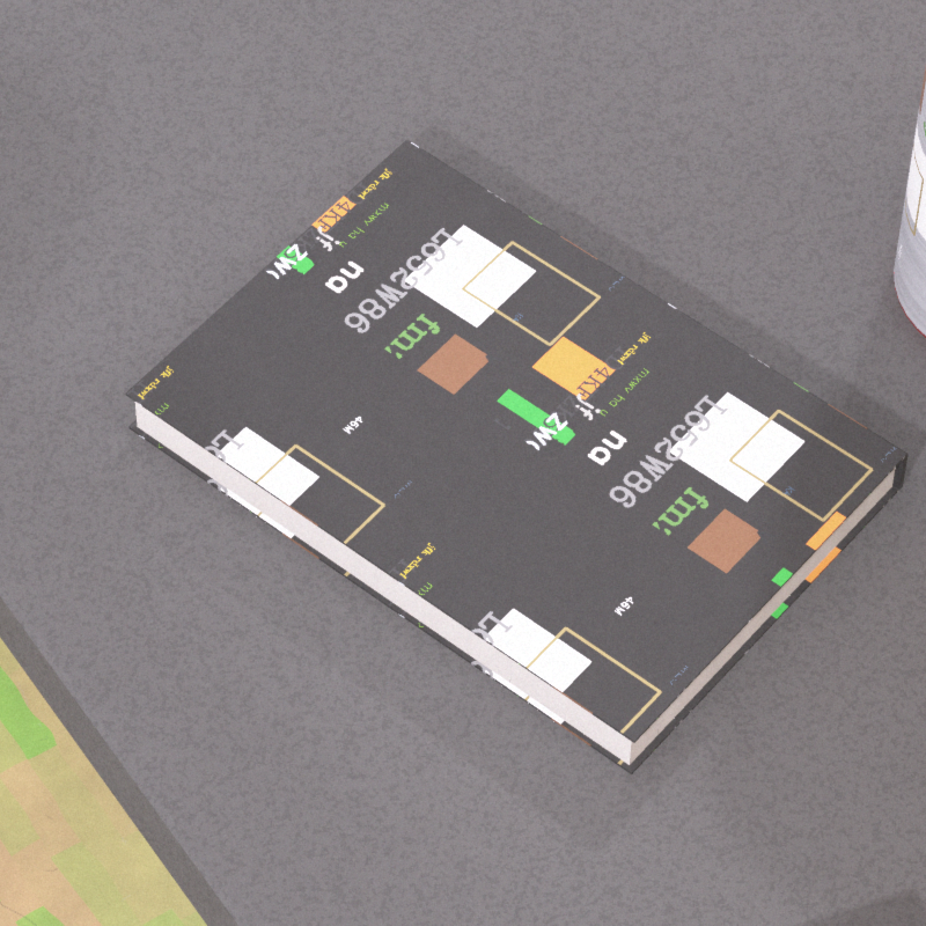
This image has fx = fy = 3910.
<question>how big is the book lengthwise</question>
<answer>18.4cm.</answer>
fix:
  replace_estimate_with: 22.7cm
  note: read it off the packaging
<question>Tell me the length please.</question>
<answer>22.7cm.</answer>
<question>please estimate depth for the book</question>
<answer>135.7cm.</answer>
